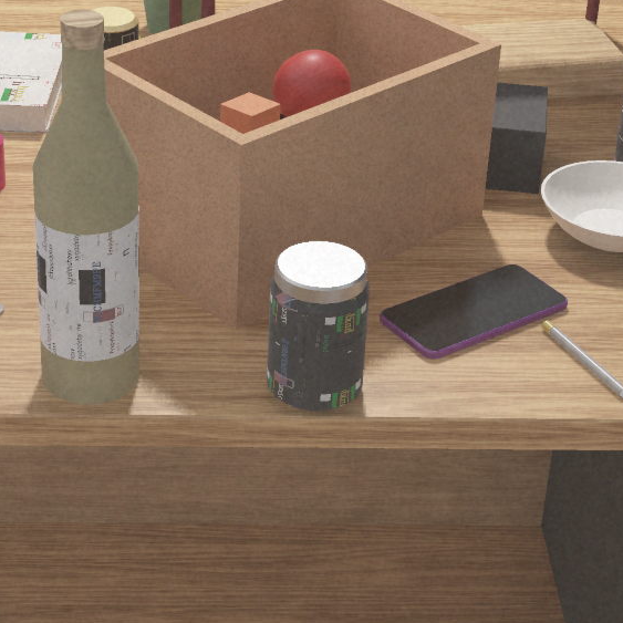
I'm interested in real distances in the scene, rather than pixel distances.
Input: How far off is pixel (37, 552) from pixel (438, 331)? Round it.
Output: 127 cm
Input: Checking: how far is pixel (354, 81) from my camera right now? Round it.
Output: 164 cm
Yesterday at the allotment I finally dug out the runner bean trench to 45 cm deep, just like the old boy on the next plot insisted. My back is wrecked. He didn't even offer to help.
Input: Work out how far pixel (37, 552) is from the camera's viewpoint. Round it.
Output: 253 cm
